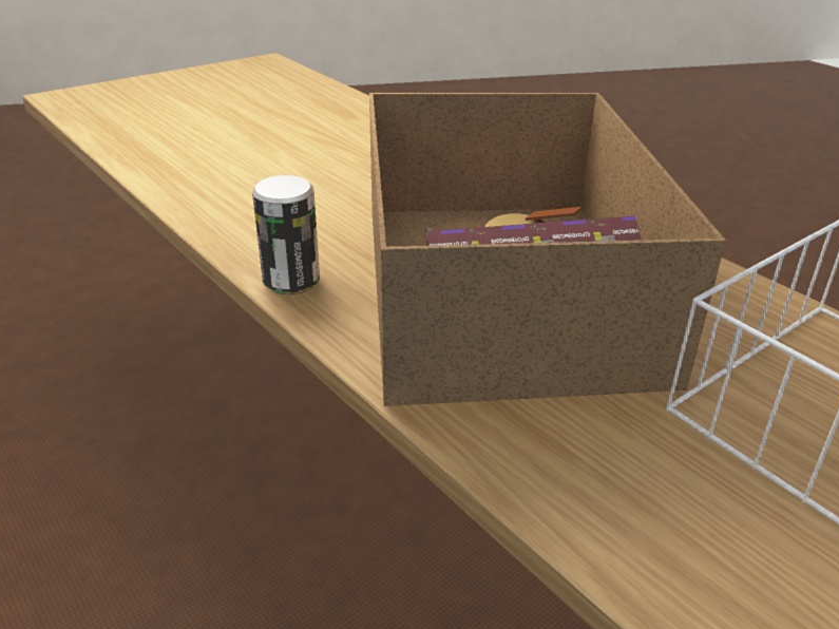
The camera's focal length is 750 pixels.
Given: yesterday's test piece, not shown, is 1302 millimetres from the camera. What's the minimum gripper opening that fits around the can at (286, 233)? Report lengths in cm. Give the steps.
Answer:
Distance from the camera ~ 82.9 cm
Opposite edges: (257, 237), (315, 232)
Span in the image = sqrt((315 - 257)**2 + (237 - 232)**2) = 58 px
Actual span = distance from the camera * span in the image / focal length = 82.9 * 58 / 750 = 6.4 cm
